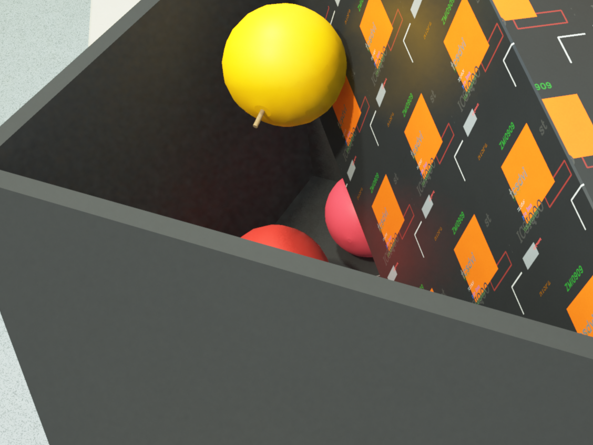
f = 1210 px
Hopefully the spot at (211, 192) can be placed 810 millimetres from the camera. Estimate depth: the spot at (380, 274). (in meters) 0.649 metres
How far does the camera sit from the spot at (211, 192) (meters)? 0.736 metres
